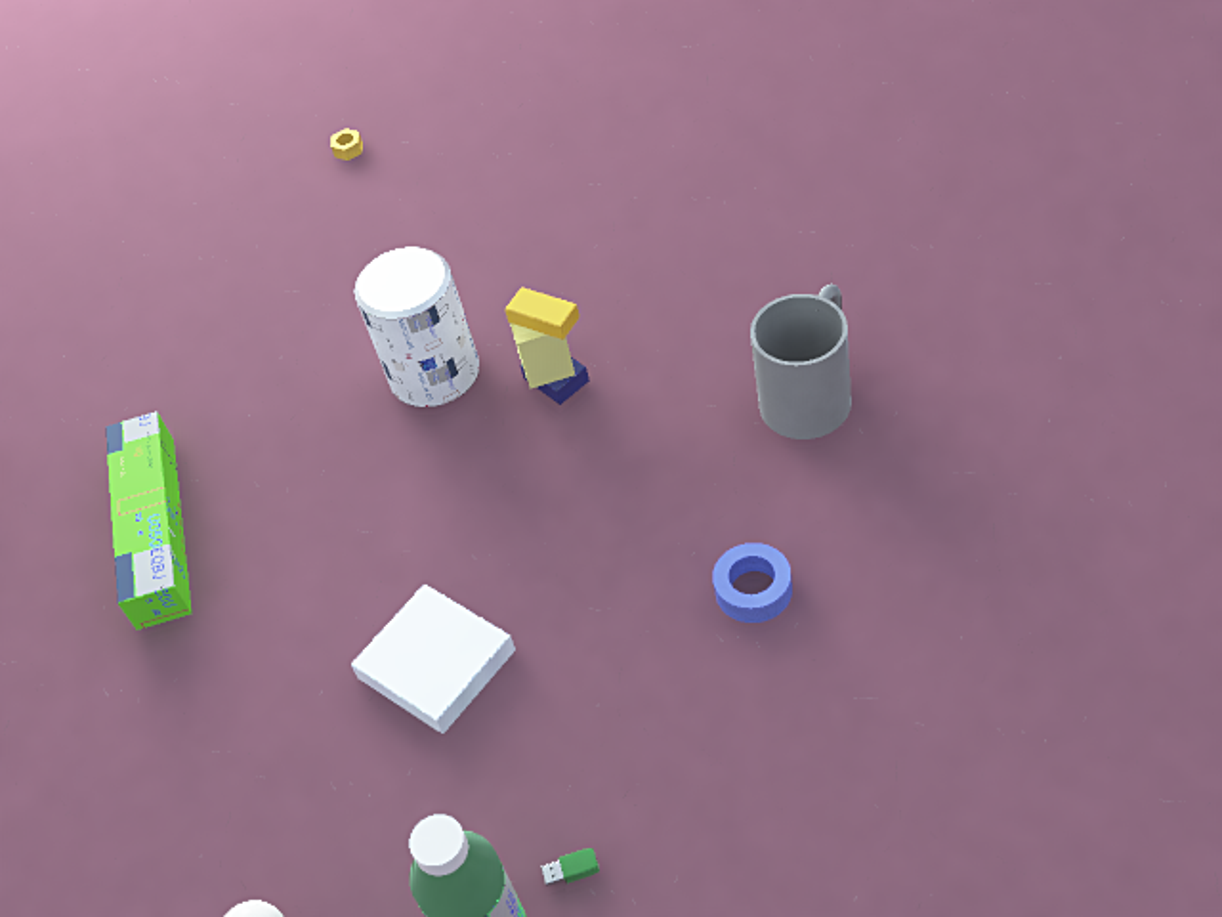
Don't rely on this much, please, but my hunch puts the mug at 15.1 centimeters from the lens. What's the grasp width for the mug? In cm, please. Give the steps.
Depth ≈ 114.8 cm
Edges: (754, 369), (849, 358)
Size in the image = √((849 - 754)² + (369 - 358)²) = 96 px
Focal length ≈ 1610 px
Actual size = depth × size in the image / focal length = 114.8 × 96 / 1610 = 6.8 cm
